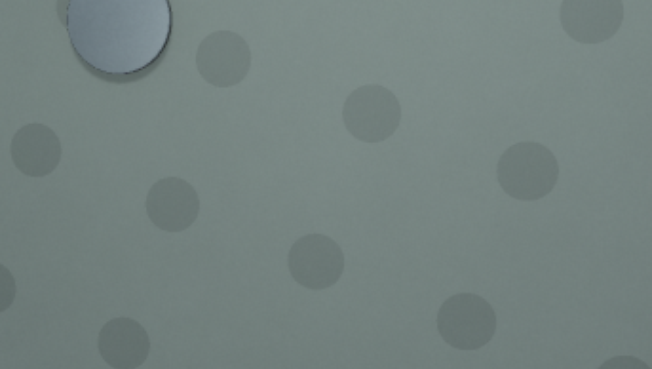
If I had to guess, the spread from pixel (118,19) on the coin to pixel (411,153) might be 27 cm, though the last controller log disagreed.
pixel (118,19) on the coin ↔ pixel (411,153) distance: 7 cm
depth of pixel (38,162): 20.2 cm
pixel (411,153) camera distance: 19.3 cm
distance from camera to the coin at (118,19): 19.4 cm
